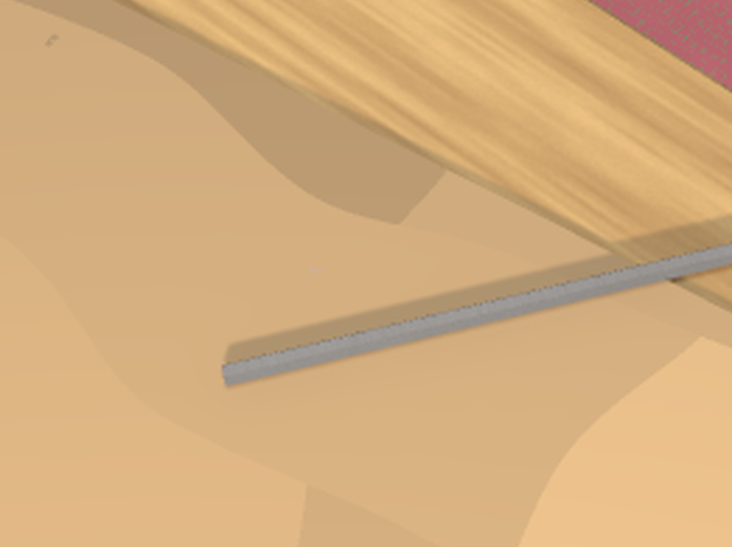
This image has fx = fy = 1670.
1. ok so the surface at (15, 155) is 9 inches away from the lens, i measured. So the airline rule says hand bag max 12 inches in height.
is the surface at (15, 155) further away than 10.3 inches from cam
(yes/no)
no
